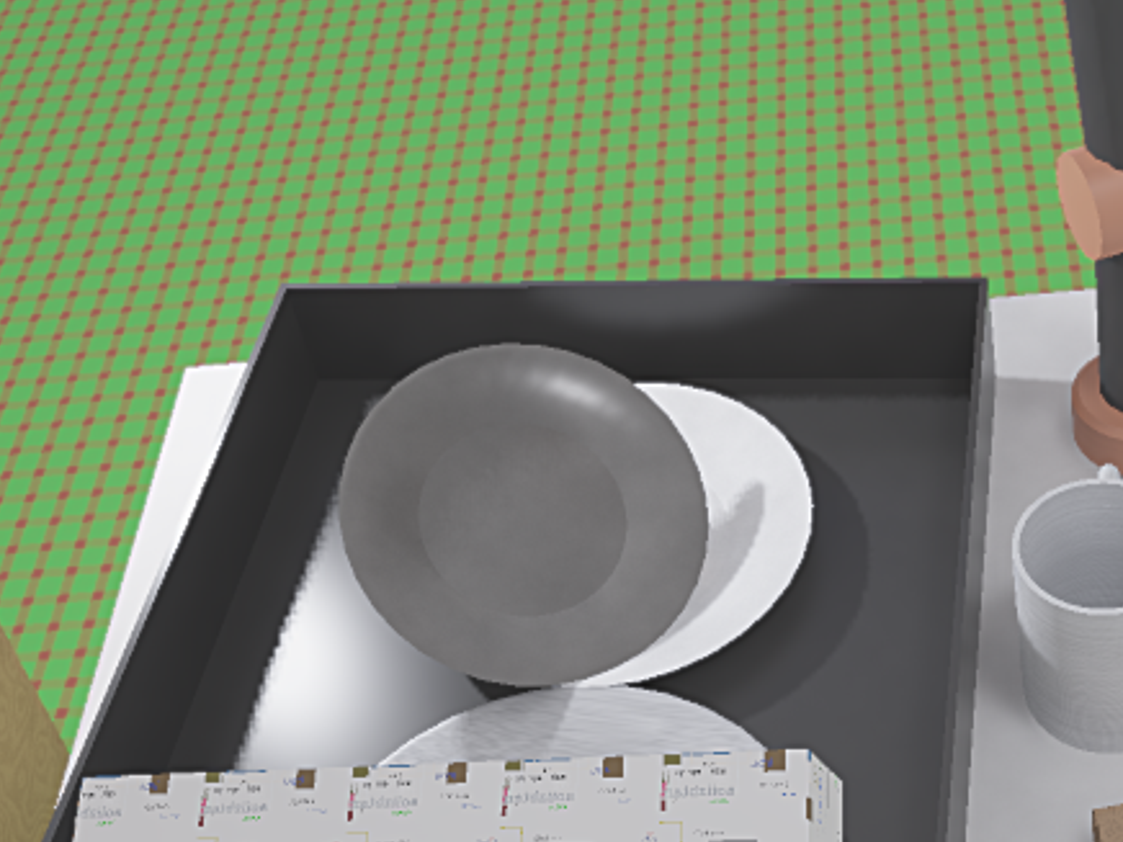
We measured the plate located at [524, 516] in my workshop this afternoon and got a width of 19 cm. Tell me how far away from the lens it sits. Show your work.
Actual span = 19.0 cm, as given
Endpoints: (341, 514), (707, 514)
Span in the image = 707 - 341 = 366 px
Focal length ~ 2220 px
Depth = focal length * actual span / span in the image = 2220 * 19.0 / 366 = 115.2 cm
